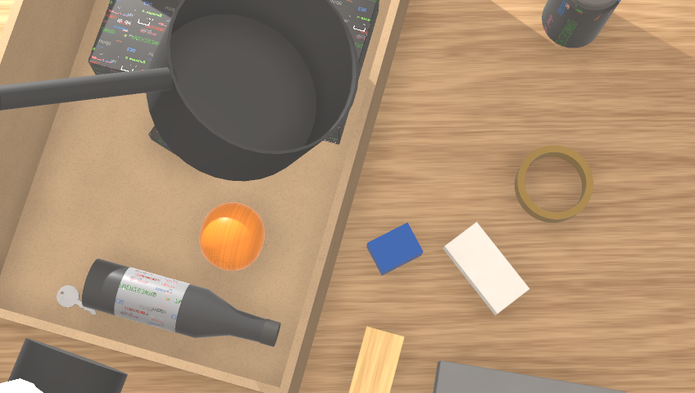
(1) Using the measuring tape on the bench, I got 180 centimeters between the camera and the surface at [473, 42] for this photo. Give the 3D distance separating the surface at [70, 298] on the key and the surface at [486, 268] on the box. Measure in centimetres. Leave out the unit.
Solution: 66
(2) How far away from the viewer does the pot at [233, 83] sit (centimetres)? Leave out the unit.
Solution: 152.8
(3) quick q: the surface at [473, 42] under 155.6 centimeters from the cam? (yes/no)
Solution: No
